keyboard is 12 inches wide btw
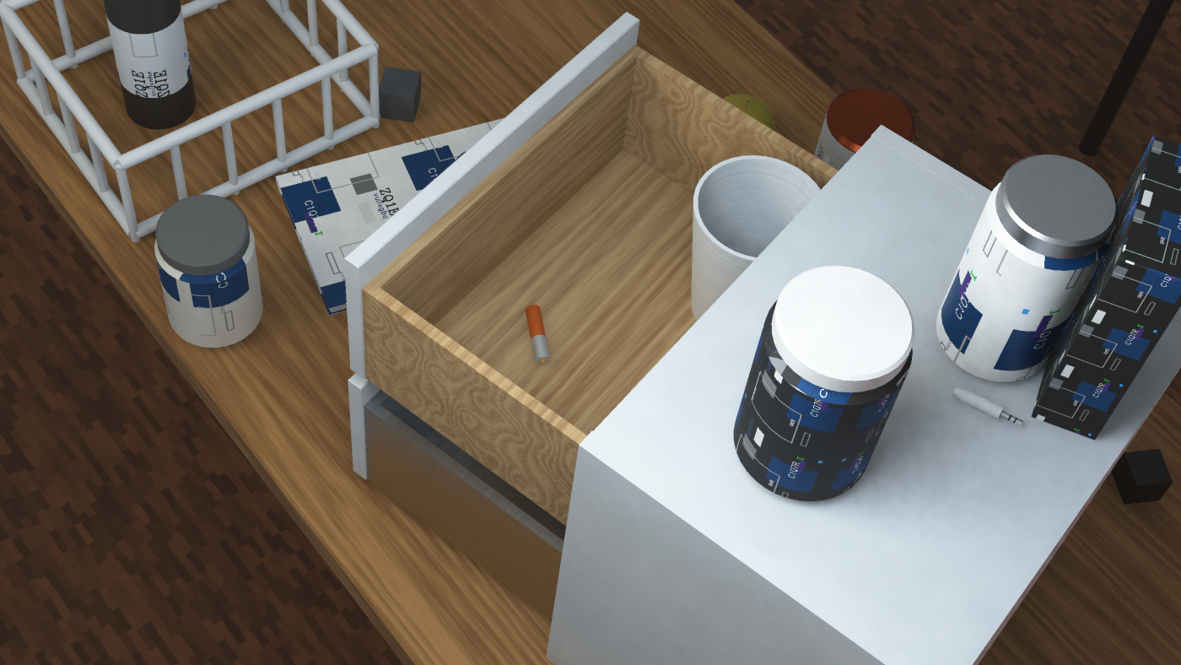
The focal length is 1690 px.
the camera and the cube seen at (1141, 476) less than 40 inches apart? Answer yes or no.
No.
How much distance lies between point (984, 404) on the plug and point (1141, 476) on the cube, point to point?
Approximately 14.5 inches.
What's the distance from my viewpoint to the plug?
39.1 inches.
